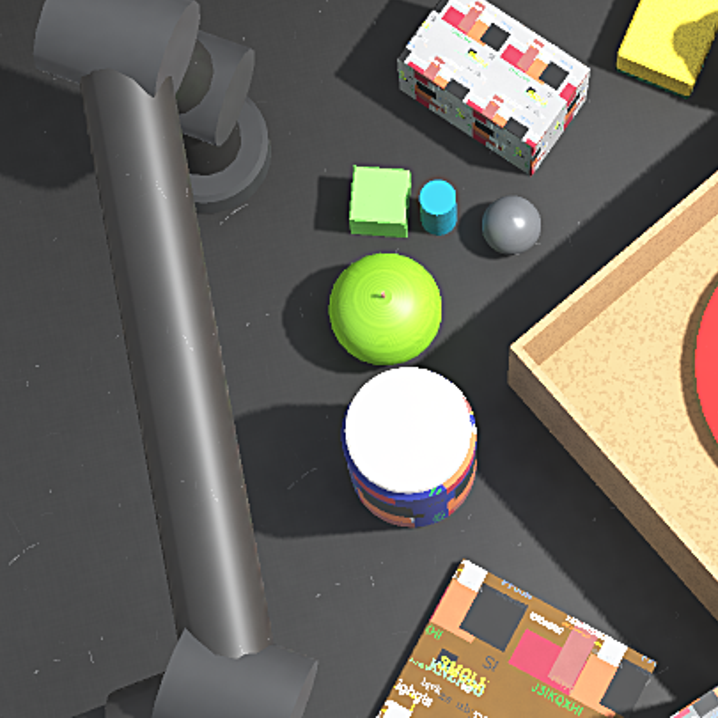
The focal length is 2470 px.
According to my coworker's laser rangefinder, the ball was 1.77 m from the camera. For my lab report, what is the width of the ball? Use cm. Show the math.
Distance from the camera ≈ 177.0 cm (your figure)
Opposite edges: (483, 225), (539, 225)
Apparent size = 539 − 483 = 56 px
Real size = distance from the camera × apparent size / focal length = 177.0 × 56 / 2470 = 4.0 cm
